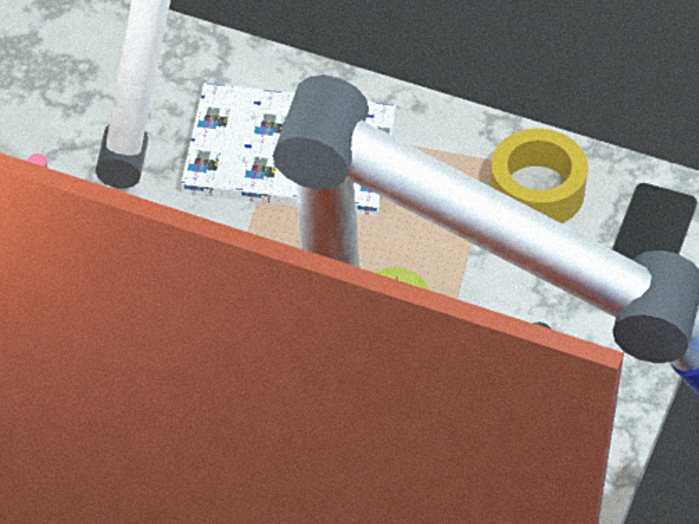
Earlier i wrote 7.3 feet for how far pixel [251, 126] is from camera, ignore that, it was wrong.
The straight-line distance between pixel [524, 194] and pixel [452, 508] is 1.9 feet.
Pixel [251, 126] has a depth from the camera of 11.8 feet.
